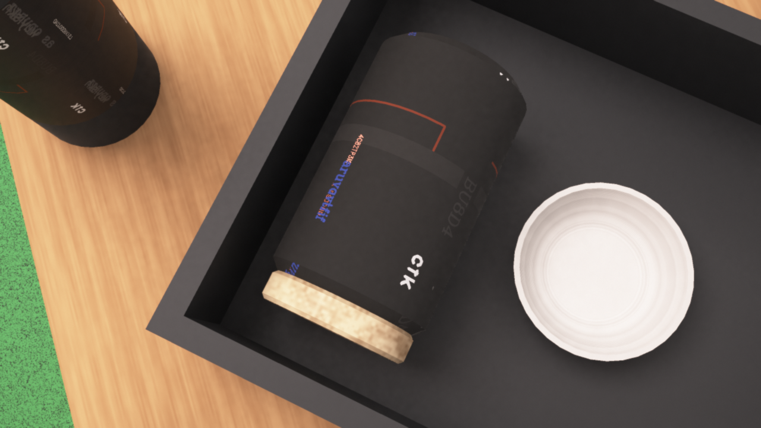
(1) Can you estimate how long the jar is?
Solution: around 147 mm
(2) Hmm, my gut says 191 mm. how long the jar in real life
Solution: around 147 mm
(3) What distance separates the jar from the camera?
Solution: around 327 mm
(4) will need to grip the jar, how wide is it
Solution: around 79 mm
